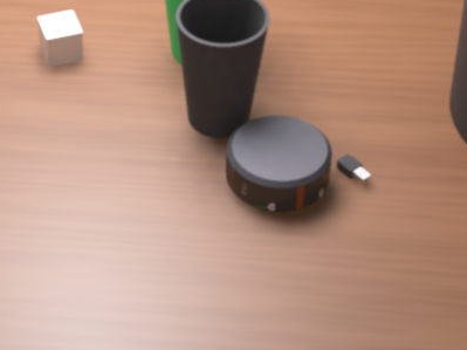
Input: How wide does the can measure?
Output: 8.3 cm.
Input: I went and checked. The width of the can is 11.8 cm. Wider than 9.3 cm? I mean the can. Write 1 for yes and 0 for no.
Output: 1
